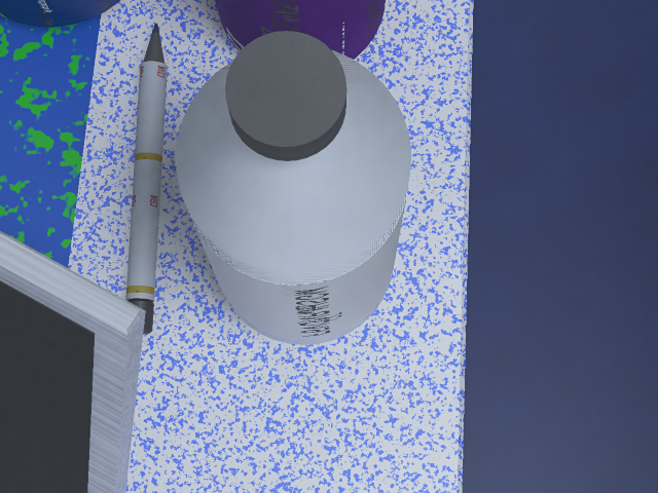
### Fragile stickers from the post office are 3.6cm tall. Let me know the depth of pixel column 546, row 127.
It's about 142.6cm away.

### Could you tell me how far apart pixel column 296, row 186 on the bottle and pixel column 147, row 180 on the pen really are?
They're about 17.9cm apart.

